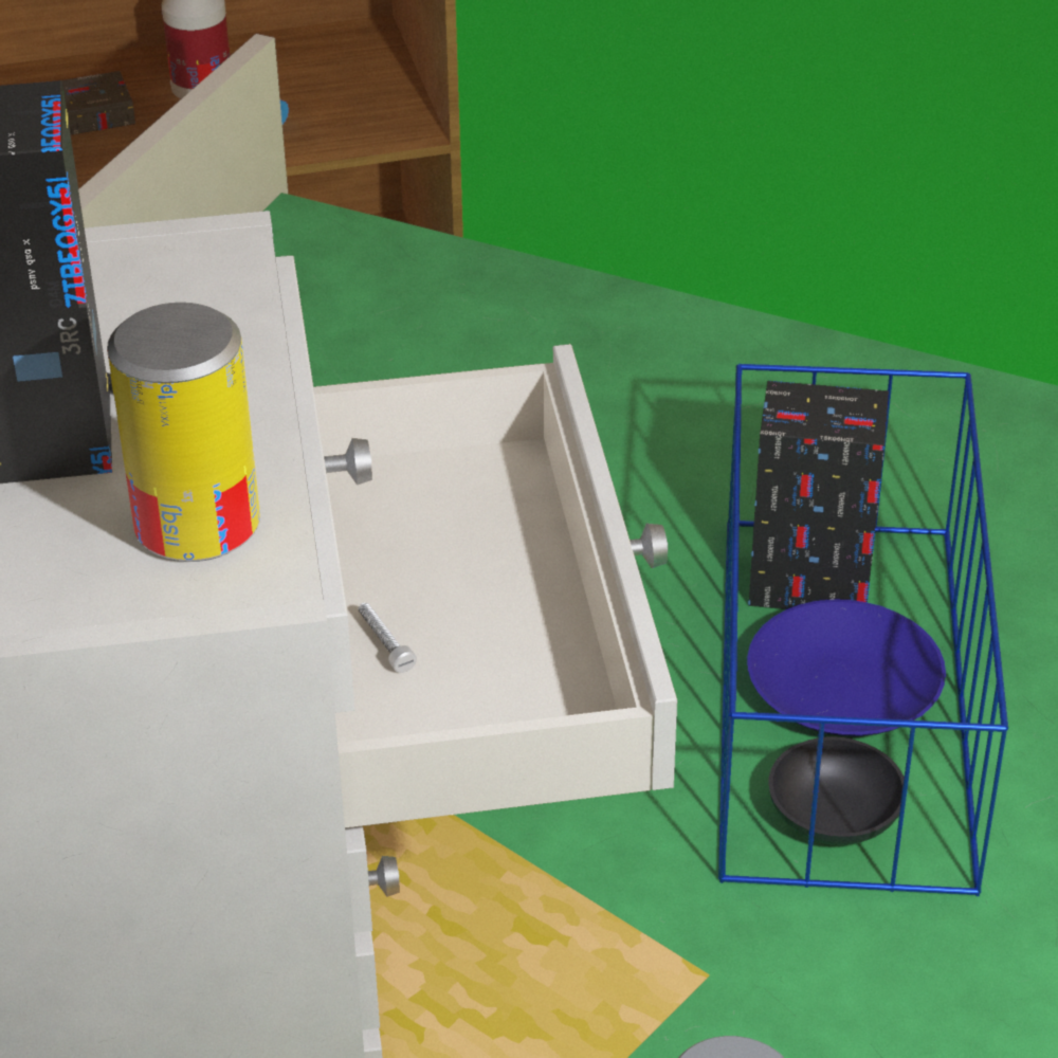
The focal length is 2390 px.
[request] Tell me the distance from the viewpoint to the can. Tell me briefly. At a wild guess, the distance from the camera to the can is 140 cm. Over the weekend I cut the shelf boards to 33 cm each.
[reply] 117.4 cm or so.
